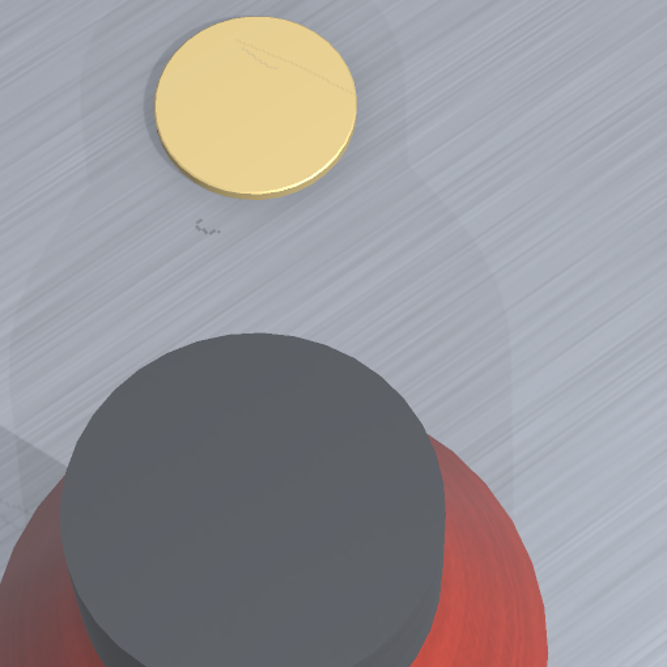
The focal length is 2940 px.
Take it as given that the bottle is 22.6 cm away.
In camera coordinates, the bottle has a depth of 22.6 cm.
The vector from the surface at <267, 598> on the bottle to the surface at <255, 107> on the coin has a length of 14.8 cm.
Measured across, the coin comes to 2.5 cm.
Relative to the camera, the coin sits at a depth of 36.7 cm.
